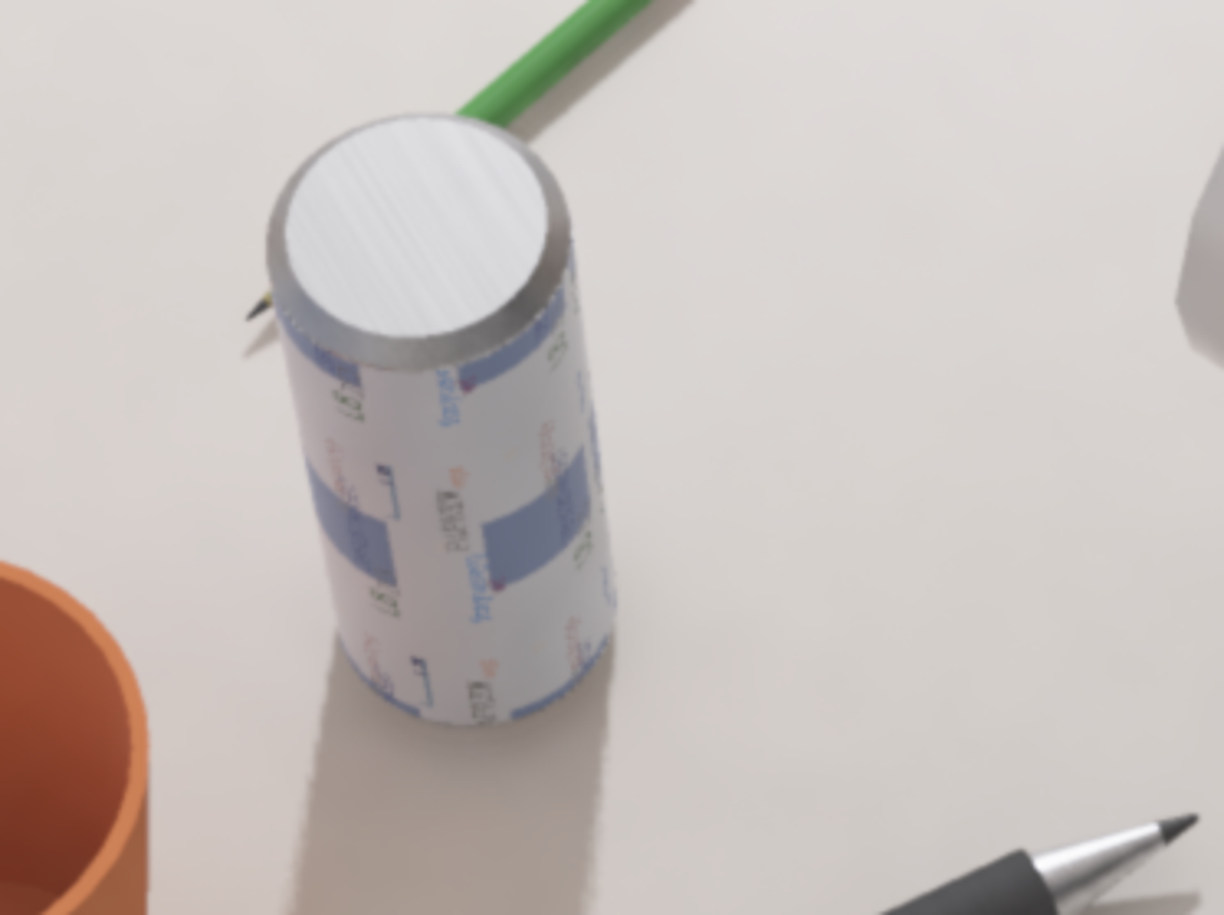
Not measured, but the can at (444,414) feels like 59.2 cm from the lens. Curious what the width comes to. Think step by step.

Distance ≈ 112.5 cm
Edges: (302, 446), (593, 393)
Size in pixels = sqrt((593 - 302)^2 + (446 - 393)^2) = 296 px
Focal length ≈ 6380 px
Physical size = distance * size in pixels / focal length = 112.5 * 296 / 6380 = 5.2 cm
